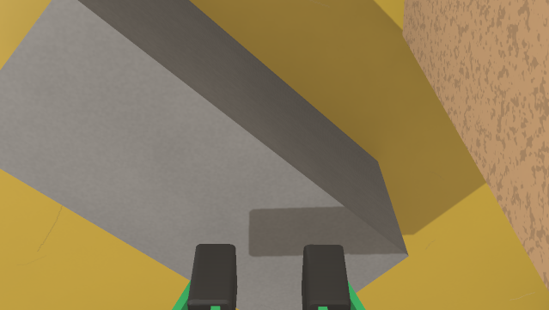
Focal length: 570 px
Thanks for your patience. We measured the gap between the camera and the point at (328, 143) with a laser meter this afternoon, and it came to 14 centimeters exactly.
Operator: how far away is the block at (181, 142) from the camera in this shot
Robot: 11 centimeters.
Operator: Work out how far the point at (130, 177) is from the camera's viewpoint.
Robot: 11.5 centimeters.
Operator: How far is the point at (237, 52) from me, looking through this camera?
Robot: 13.5 centimeters.
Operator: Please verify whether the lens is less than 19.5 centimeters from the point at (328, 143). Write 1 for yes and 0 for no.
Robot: 1
